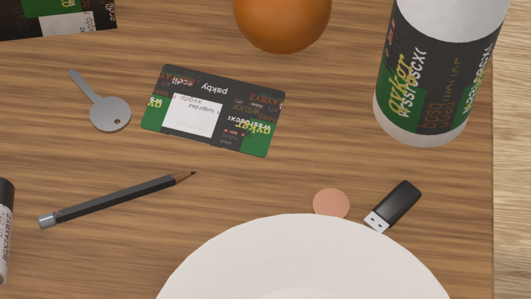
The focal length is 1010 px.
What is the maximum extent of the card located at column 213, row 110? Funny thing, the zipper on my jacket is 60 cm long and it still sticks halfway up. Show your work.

Depth ≈ 66.8 cm
Edge pixels: (151, 94), (275, 125)
Size in pixels = √((275 - 151)² + (125 - 94)²) = 128 px
True size = depth × size in pixels / focal length = 66.8 × 128 / 1010 = 8.5 cm
